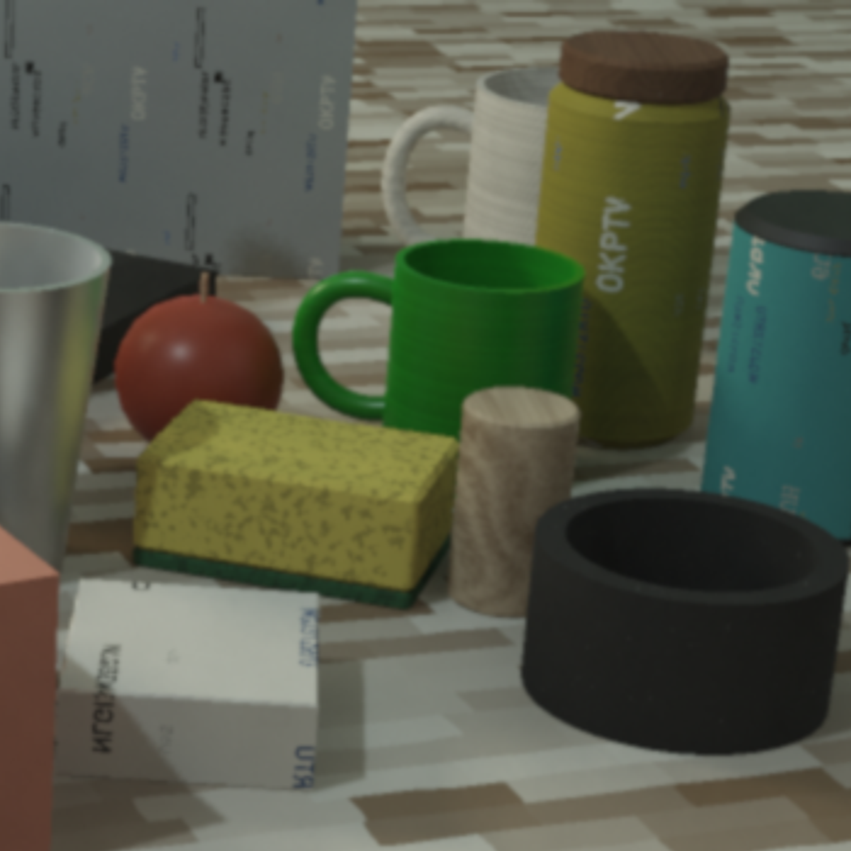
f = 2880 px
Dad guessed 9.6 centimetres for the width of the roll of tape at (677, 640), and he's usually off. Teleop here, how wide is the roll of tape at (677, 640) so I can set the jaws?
Around 9.1 centimetres, I'd say.
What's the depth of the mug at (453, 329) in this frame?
100.1 centimetres.
